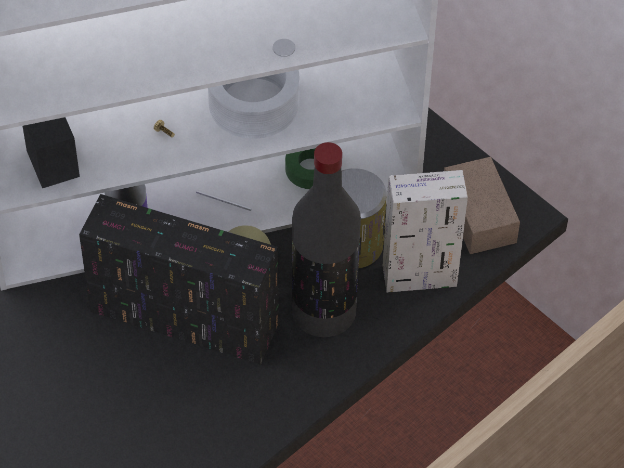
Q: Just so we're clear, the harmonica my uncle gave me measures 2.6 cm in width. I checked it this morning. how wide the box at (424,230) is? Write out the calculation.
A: Depth: about 230.4 cm
Opposite edges: (384, 228), (462, 233)
Size in pixels = sqrt((462 - 384)^2 + (233 - 228)^2) = 78 px
Focal length: about 2000 px
Real size = depth * size in pixels / focal length = 230.4 * 78 / 2000 = 9.0 cm
